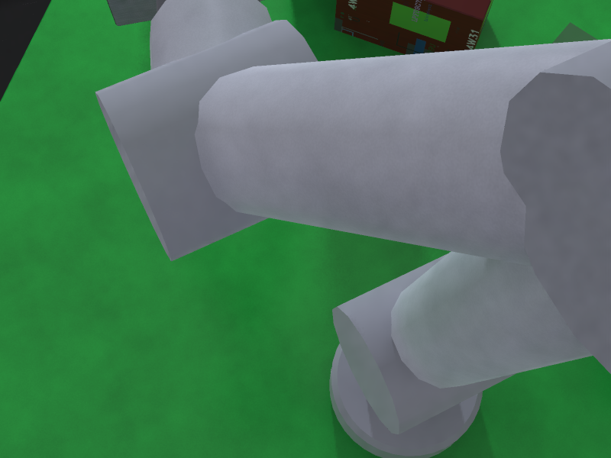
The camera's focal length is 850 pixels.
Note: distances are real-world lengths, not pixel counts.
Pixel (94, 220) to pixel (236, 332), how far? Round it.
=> 15 cm
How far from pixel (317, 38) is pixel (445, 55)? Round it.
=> 50 cm
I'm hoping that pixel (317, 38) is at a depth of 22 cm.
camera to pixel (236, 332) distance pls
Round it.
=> 64 cm
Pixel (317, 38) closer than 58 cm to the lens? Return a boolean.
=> false
